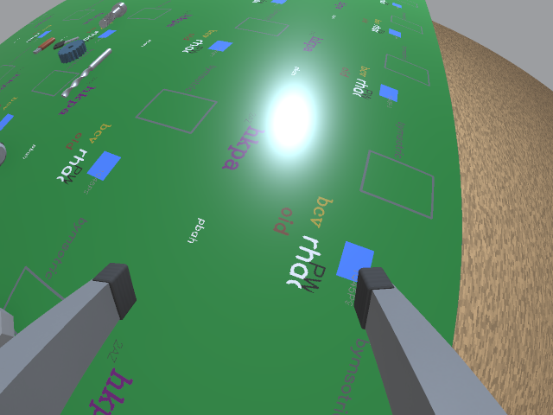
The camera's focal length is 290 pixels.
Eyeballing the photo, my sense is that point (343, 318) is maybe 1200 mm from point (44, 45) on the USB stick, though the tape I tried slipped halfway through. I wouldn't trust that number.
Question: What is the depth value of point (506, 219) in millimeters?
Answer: 1385 mm

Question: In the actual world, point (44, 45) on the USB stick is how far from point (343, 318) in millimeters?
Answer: 545 mm

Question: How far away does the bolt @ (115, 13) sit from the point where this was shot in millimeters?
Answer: 329 mm

